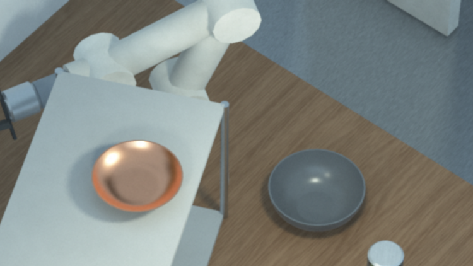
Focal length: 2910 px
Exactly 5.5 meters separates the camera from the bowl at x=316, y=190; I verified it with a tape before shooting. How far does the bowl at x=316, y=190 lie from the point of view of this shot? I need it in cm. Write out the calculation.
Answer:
Distance = 550.0 cm (from the question)
Answer: 550.0 cm
